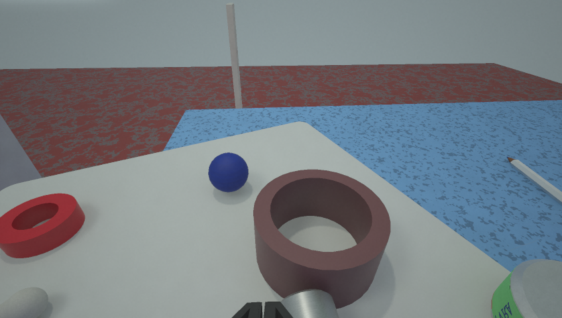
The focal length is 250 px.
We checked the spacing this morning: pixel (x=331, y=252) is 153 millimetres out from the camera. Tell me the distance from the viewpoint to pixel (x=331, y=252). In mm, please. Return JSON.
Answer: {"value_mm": 153}
